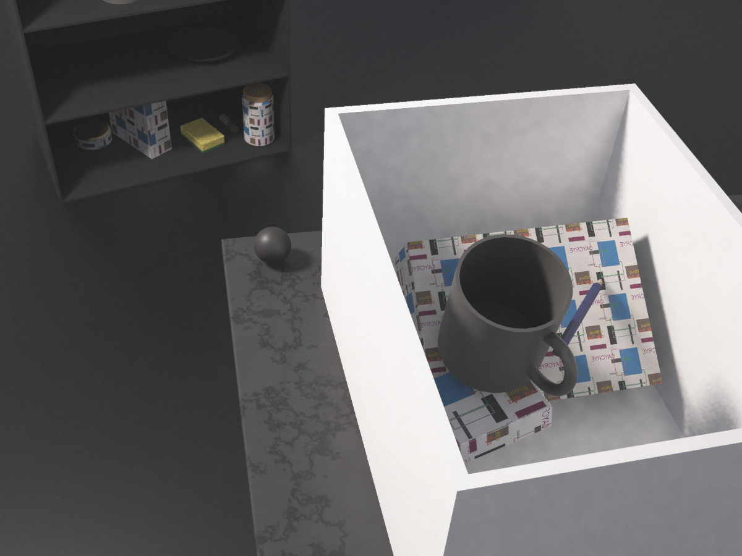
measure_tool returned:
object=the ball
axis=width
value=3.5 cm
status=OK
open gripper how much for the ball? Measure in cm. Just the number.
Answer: 3.5
